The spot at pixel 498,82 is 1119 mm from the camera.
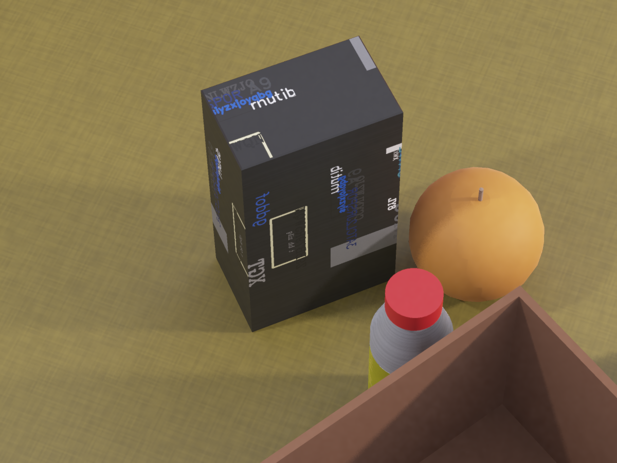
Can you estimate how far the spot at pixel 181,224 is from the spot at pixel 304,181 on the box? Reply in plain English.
In the real scene, the spot at pixel 304,181 on the box and the spot at pixel 181,224 are separated by 152 mm, point to point.
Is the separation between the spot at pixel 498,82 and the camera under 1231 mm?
yes
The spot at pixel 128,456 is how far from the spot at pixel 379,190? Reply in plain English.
Between the spot at pixel 379,190 and the spot at pixel 128,456, the distance is 187 mm.
